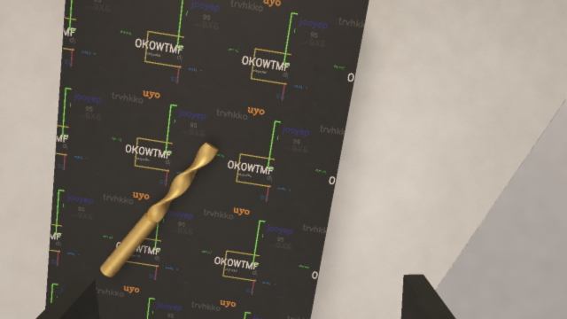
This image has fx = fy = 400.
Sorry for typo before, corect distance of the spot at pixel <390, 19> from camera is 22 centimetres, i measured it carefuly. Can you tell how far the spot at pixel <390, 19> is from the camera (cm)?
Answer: The camera is 22 centimetres from the spot at pixel <390, 19>.
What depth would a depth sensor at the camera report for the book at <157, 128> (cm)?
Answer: The depth is 19.7 centimetres.
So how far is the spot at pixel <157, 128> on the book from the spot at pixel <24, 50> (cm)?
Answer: Straight line: 9.8 centimetres.
